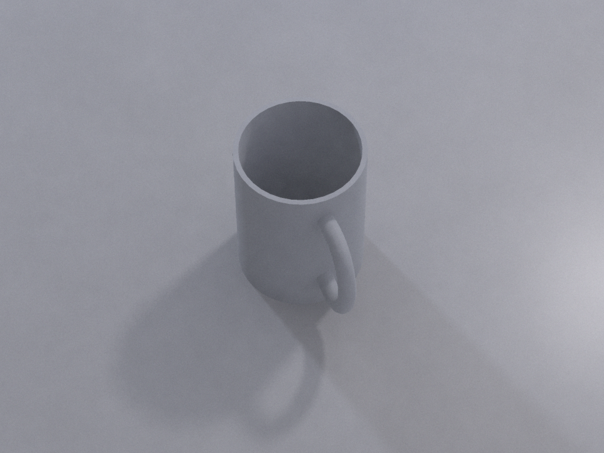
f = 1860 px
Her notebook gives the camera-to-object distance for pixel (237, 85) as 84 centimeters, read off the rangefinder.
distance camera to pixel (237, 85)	84 centimeters
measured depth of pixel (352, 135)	74.3 centimeters
